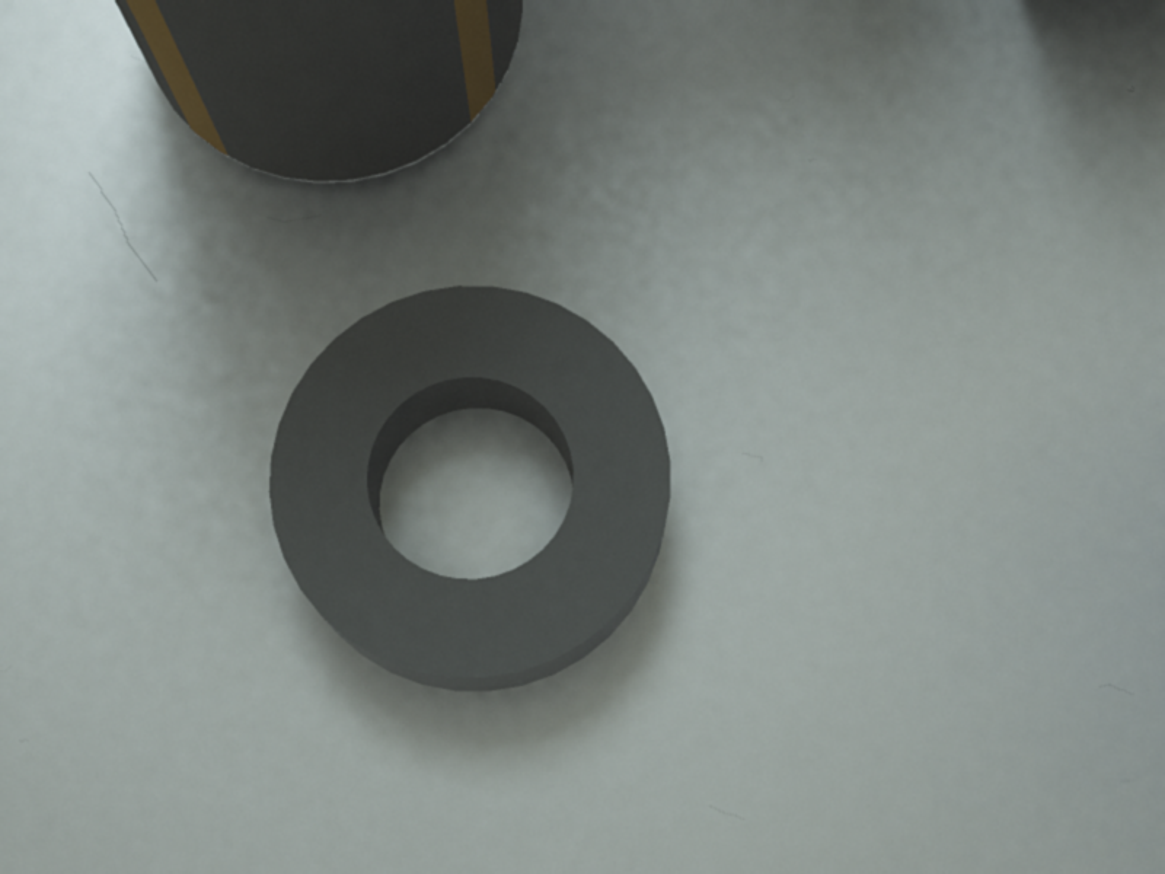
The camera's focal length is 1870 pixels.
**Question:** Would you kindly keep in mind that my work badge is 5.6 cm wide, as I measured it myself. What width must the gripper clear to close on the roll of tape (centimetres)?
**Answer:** Close to 6.3 cm.

